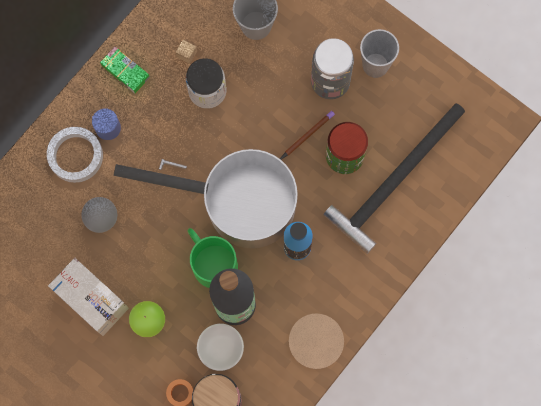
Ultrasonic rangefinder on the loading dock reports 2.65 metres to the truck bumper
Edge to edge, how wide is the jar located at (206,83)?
0.07 metres
